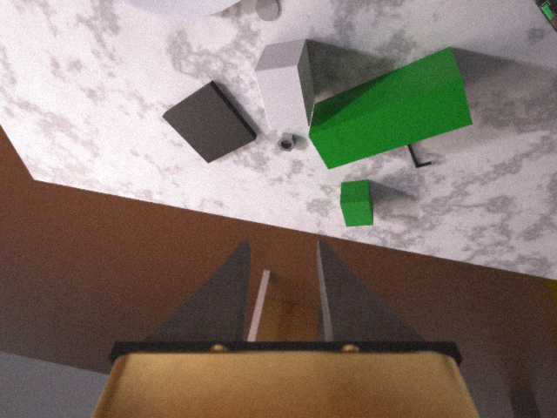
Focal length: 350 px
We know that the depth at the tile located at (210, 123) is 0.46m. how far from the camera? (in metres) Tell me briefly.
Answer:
0.46m from the camera.
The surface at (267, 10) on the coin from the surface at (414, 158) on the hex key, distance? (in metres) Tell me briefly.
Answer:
0.254m
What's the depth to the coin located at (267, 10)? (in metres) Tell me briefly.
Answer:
The depth is 0.354m.
